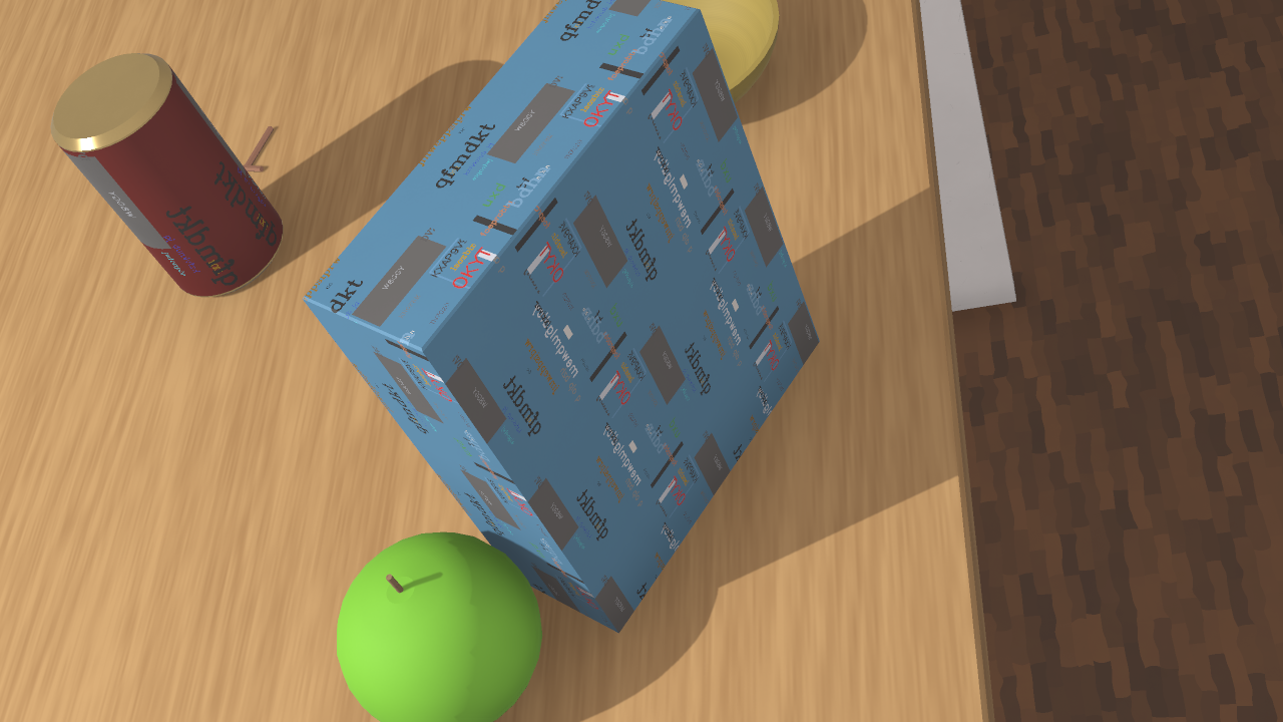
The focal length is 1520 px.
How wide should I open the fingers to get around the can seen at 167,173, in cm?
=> 6.5cm
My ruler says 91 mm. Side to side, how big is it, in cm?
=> 9.1cm
